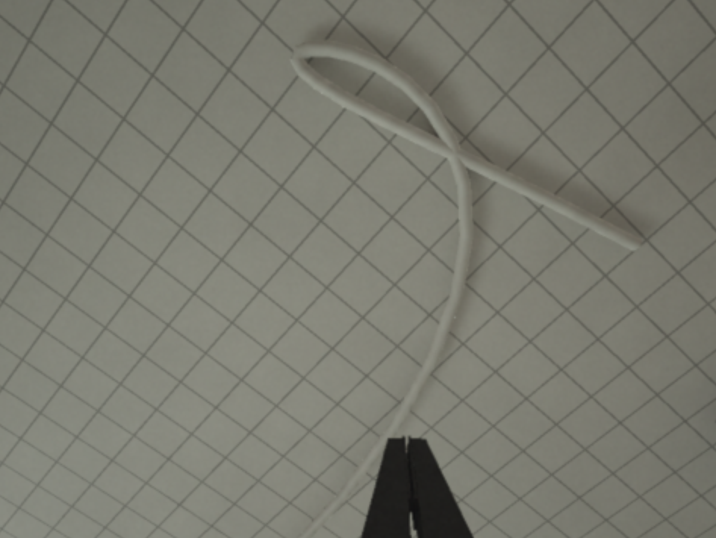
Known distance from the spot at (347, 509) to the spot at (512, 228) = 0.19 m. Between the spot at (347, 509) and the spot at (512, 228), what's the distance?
Using the given value, 0.19 m.

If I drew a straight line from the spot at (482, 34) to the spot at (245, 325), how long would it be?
0.173 m

